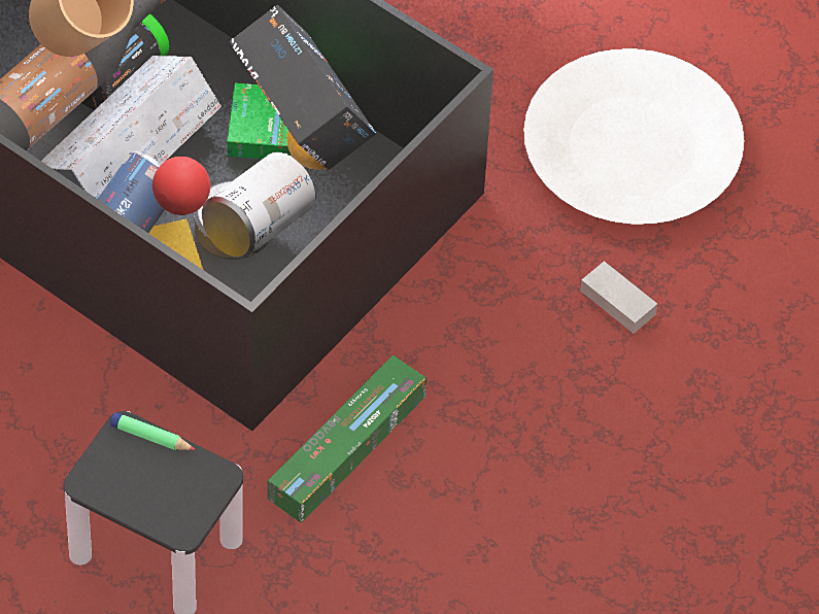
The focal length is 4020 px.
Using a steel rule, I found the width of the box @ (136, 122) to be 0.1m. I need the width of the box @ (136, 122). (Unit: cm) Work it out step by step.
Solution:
Real size = 10.0 cm (as stated)
Answer: 10.0 cm
